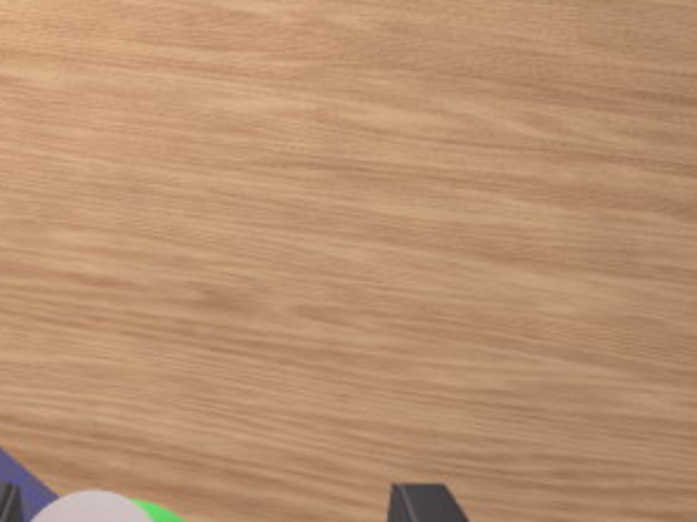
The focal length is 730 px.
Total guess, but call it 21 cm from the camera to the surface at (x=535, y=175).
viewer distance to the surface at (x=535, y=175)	45.4 cm
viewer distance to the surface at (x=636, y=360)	38.3 cm
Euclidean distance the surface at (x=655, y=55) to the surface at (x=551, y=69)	7.3 cm
